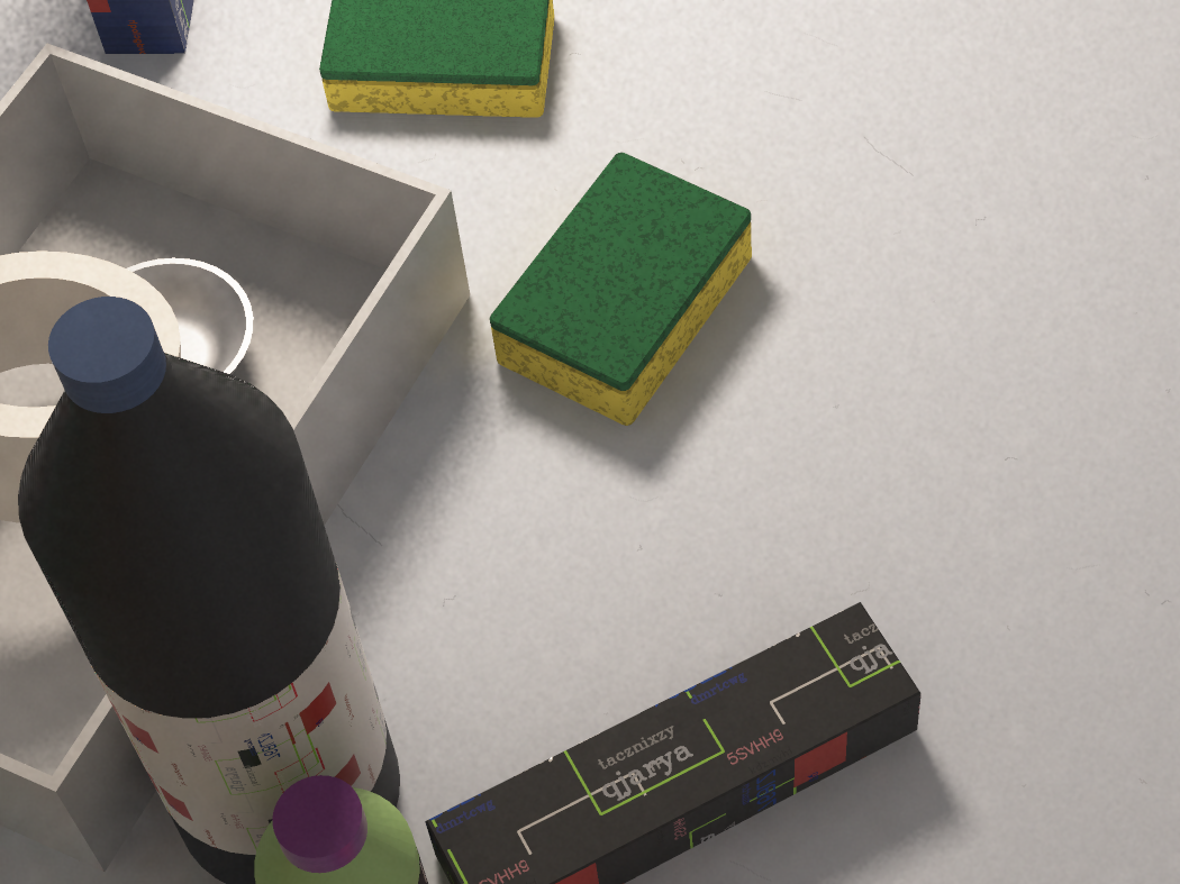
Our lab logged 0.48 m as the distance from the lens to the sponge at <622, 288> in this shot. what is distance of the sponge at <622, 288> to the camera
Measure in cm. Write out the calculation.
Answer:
Depth = 48.0 cm (from the question)
No estimate is needed, so the answer is 48.0 cm.
